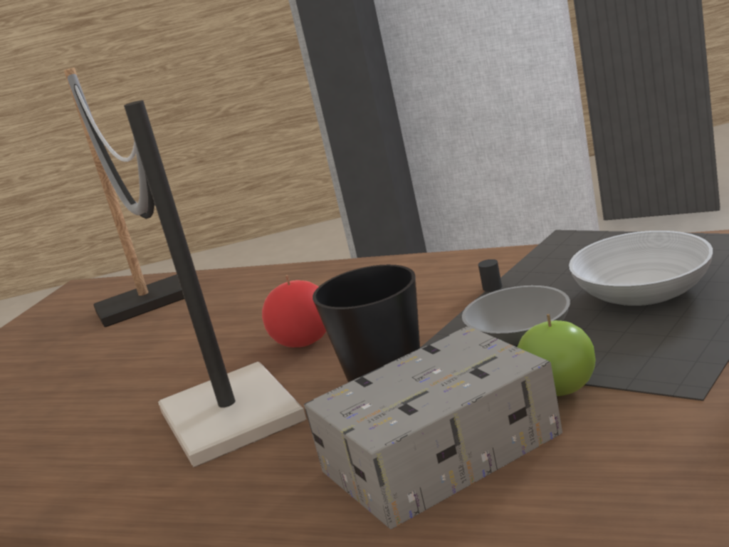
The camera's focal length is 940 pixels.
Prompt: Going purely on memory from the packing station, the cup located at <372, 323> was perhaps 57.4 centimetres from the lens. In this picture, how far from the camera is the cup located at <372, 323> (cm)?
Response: approximately 77.1 centimetres

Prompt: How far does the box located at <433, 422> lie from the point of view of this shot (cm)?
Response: approximately 64.2 centimetres

